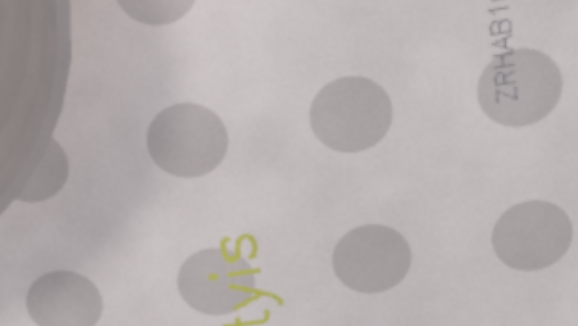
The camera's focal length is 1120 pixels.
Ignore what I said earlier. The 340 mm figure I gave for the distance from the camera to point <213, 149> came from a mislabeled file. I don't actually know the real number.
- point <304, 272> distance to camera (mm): 296
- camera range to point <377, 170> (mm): 285
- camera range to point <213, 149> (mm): 280
